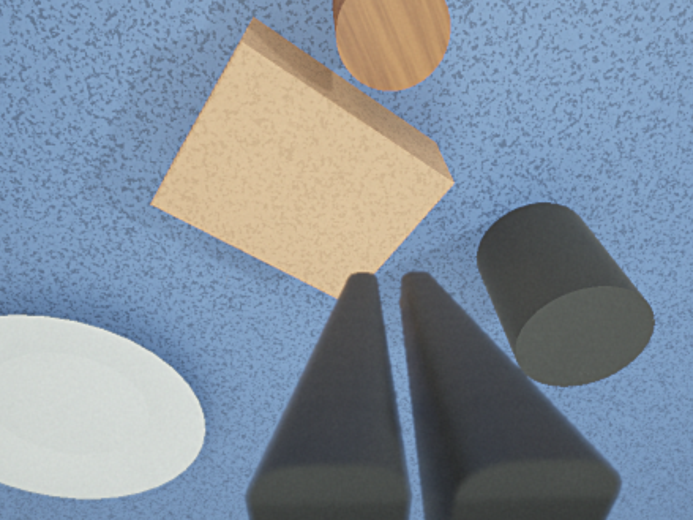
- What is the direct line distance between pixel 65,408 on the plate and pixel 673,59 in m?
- About 0.4 metres.
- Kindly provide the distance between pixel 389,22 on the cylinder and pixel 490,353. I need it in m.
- About 0.134 metres.
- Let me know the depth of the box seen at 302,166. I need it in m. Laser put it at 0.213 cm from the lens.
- That 0.213 cm doesn't fit this picture. I'd estimate 0.213 metres.
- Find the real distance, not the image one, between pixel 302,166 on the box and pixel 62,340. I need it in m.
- About 0.193 metres.
